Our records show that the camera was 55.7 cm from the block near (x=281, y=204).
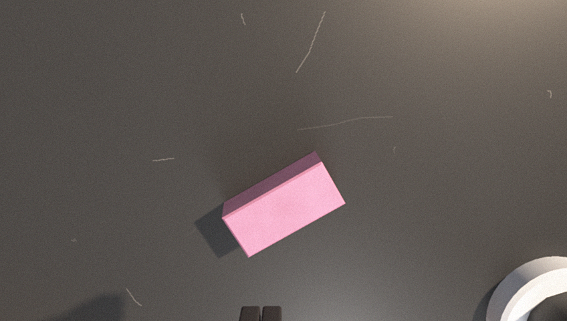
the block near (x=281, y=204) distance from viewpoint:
55.7 cm
